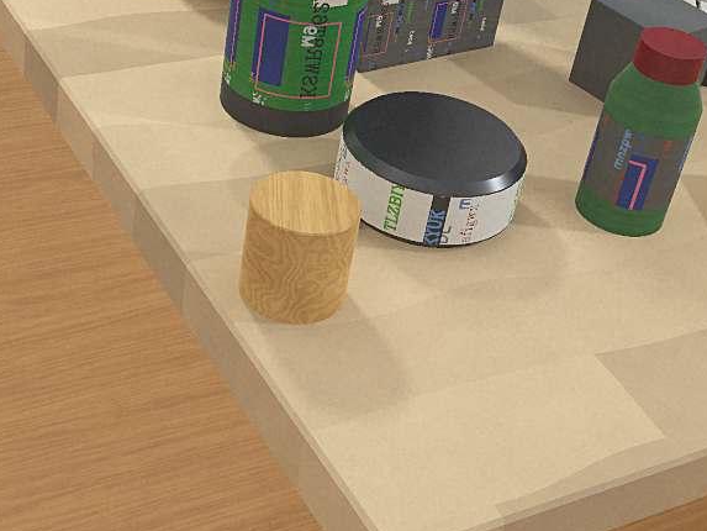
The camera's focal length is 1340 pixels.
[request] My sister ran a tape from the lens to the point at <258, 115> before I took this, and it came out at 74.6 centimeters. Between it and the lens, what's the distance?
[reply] The stated value is 74.6 centimeters.
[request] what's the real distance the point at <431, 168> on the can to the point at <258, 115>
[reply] Straight line: 12.3 centimeters.
